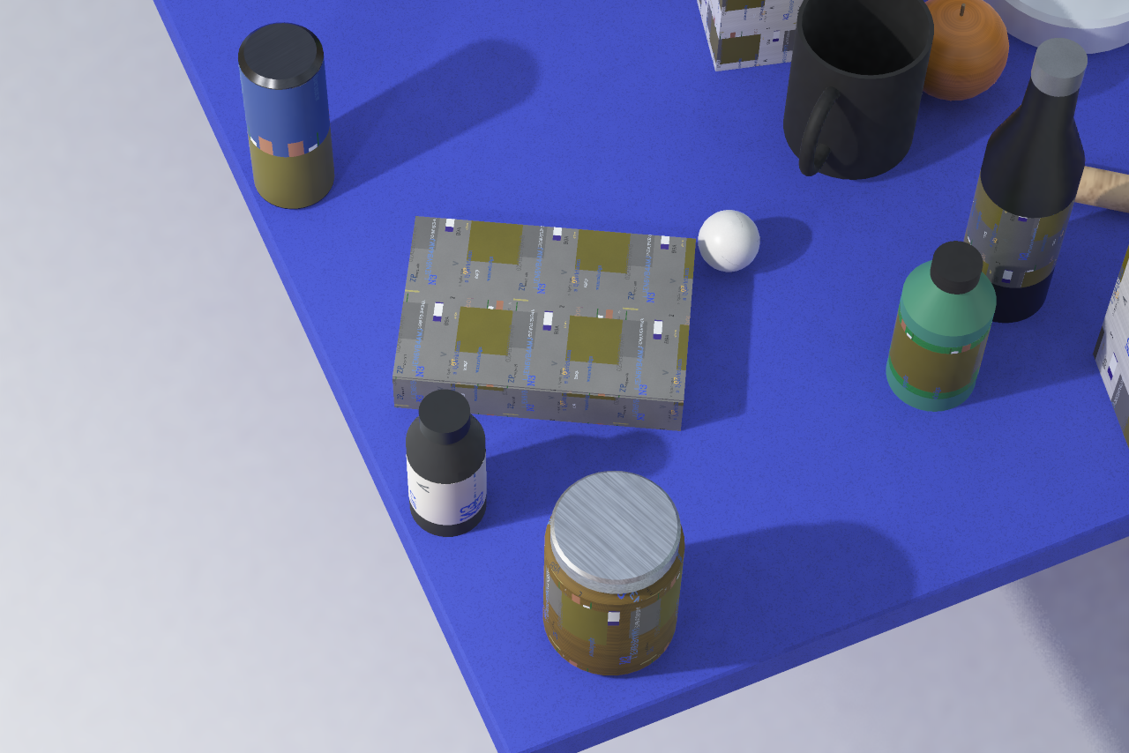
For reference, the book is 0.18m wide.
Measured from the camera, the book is 1.72m away.
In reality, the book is 0.18m wide.
